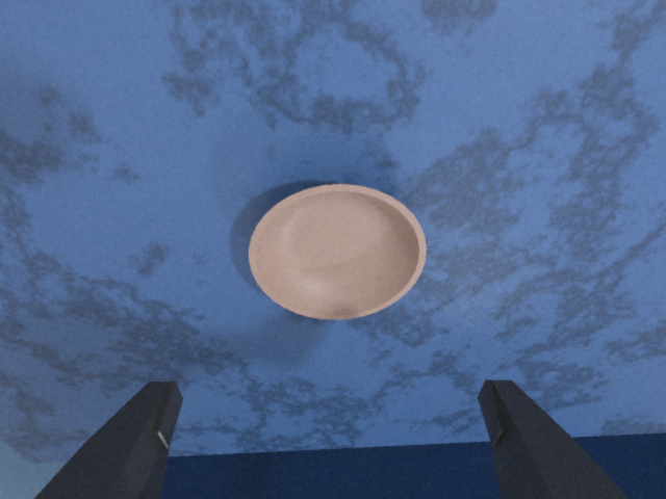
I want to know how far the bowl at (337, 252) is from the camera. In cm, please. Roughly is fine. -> 19 cm
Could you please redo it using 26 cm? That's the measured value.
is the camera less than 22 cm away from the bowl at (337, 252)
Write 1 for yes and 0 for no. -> 0
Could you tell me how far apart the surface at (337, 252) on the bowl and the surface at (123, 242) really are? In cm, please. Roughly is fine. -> 14 cm
